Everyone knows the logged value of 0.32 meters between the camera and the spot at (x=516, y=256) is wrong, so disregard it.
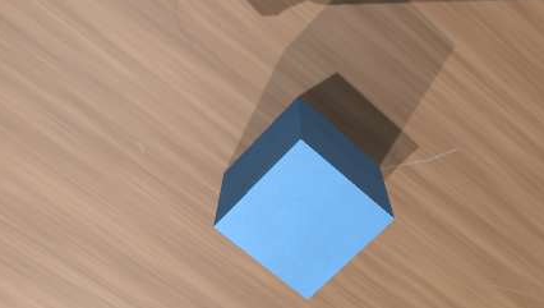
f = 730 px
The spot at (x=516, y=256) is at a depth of 0.265 meters.
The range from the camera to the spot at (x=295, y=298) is 0.273 meters.
